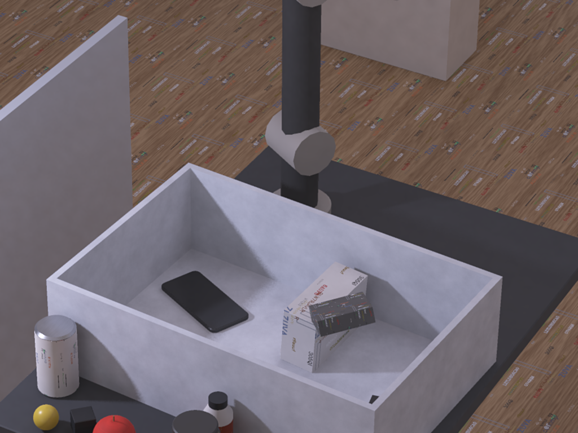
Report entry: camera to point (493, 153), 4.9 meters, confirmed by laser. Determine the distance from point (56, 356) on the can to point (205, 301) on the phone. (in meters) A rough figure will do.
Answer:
about 0.3 meters
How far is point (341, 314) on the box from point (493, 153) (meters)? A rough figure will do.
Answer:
about 1.7 meters
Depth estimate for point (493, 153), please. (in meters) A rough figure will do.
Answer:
4.9 meters
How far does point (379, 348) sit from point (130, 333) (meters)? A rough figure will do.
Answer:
about 0.4 meters
